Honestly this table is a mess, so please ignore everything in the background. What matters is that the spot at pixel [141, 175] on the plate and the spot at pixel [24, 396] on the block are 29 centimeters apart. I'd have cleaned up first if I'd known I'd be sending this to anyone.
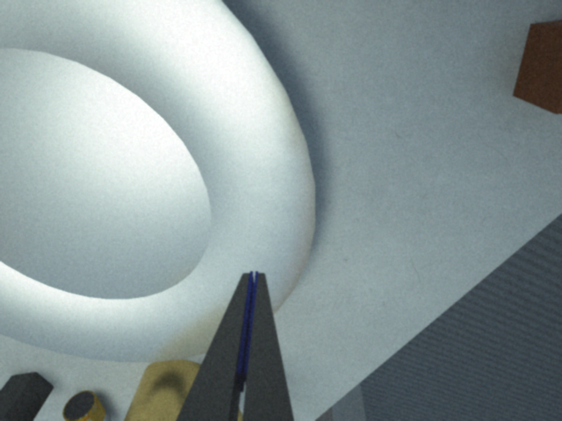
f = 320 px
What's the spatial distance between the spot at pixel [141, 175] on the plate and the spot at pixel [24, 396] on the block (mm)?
From what you told me, 290 millimetres.
